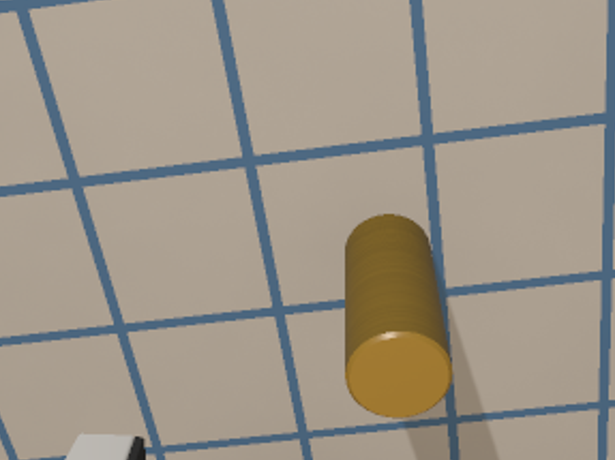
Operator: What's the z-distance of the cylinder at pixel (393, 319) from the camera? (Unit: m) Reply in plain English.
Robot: The cylinder at pixel (393, 319) sits 0.201 meters from the camera.
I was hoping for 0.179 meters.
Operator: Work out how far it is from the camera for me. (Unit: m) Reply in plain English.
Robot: The z-distance from the camera to the cylinder at pixel (393, 319) is 0.201 meters.
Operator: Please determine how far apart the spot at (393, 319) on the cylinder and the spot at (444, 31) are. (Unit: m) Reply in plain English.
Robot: Measured point to point, the spot at (393, 319) on the cylinder and the spot at (444, 31) are 0.076 meters apart.
